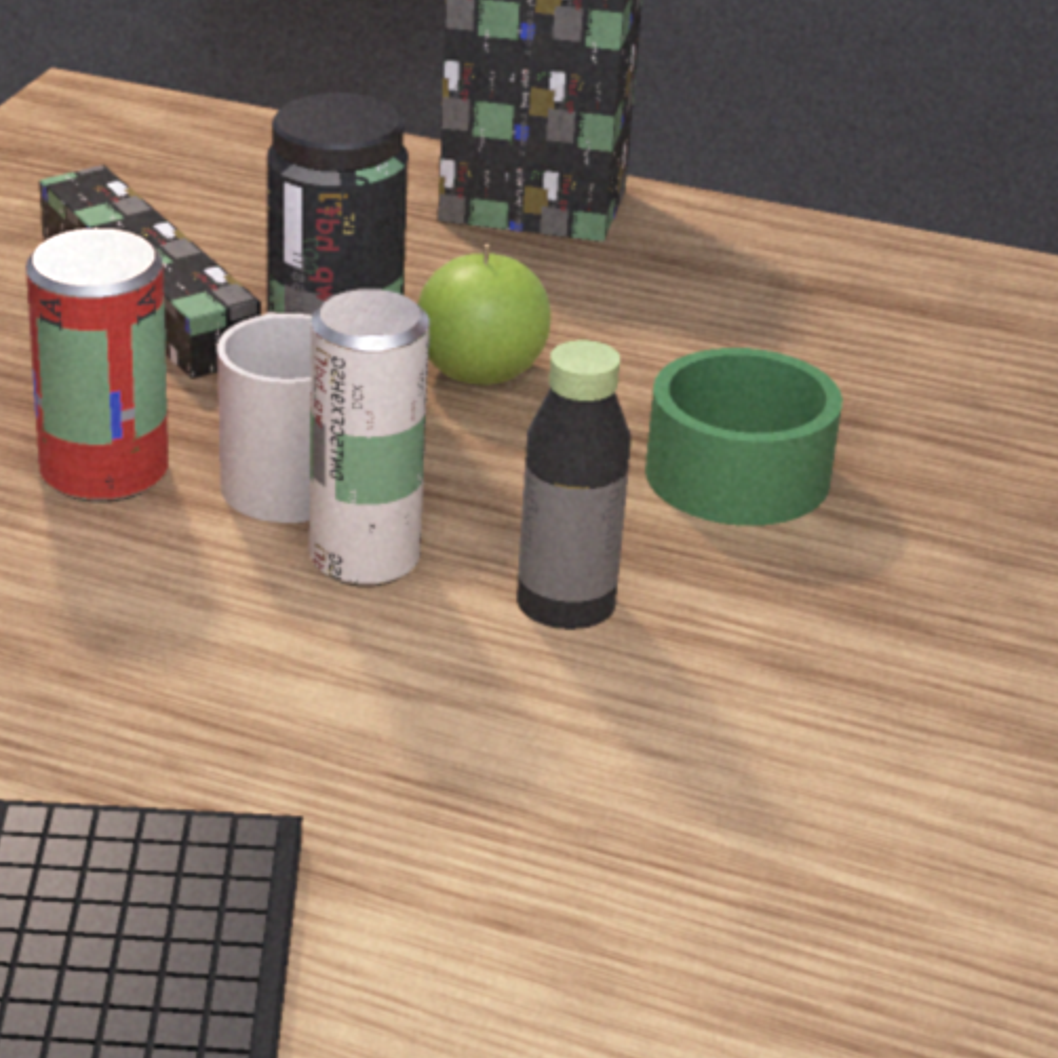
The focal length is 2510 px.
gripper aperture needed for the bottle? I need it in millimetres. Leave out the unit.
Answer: 44
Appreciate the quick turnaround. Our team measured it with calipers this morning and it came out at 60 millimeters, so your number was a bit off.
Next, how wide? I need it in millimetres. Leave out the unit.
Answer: 60
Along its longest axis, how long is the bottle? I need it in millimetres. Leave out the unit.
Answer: 187
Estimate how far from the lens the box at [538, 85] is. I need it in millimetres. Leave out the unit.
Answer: 1963
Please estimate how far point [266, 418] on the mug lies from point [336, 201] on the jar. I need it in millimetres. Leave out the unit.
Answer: 172
